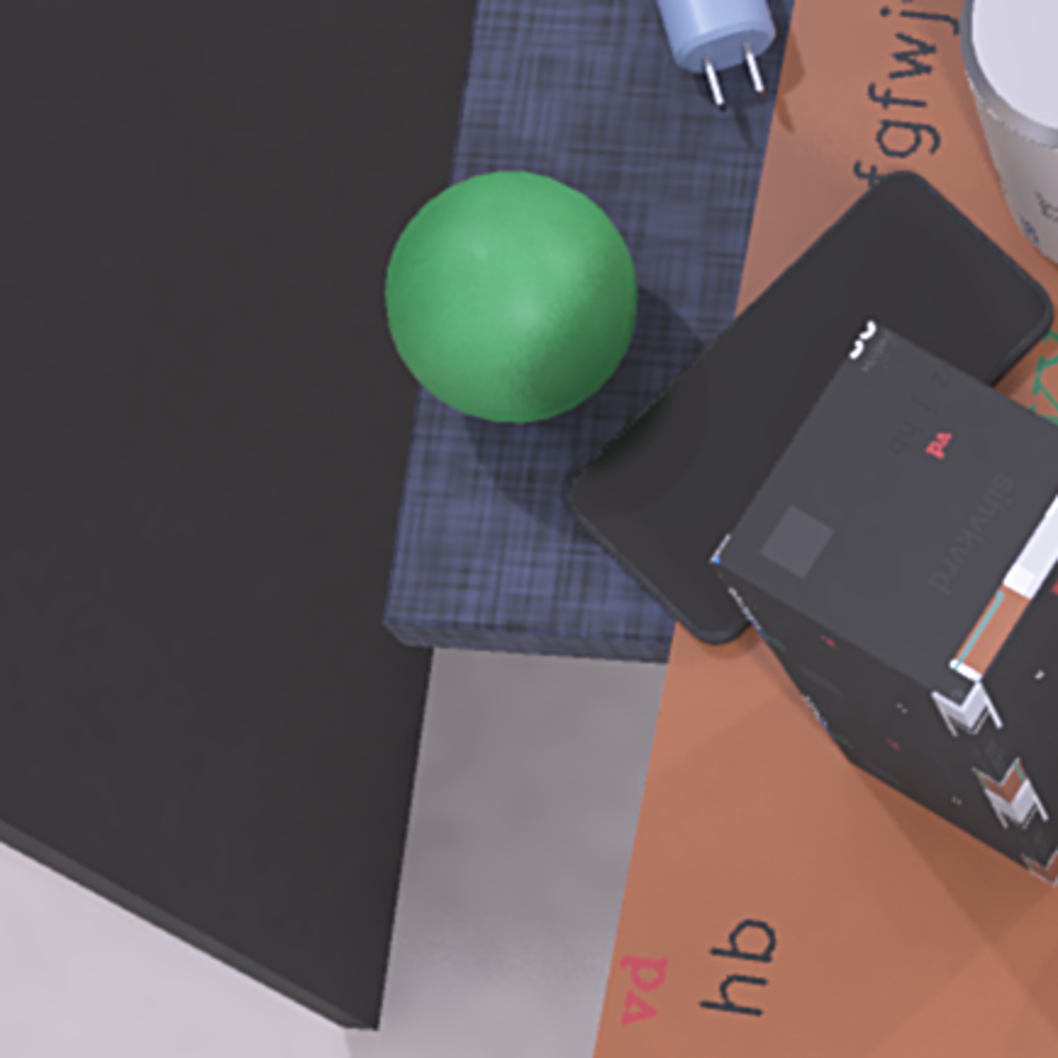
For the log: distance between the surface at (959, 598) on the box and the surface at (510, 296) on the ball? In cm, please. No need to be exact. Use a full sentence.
A straight line from the surface at (959, 598) on the box to the surface at (510, 296) on the ball would be 24 cm long.
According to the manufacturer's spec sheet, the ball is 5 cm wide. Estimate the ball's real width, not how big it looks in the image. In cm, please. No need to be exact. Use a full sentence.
The width of the ball is 5 cm.
